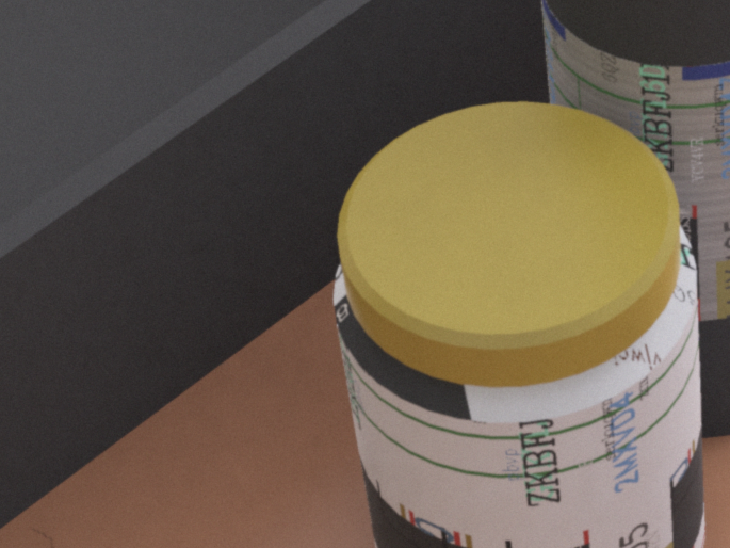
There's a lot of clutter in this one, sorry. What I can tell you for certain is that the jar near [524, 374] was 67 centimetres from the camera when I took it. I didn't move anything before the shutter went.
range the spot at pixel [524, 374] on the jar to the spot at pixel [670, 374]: 4.4 centimetres
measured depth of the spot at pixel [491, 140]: 70.8 centimetres
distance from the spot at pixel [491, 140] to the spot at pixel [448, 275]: 4.7 centimetres
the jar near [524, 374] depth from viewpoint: 67 centimetres
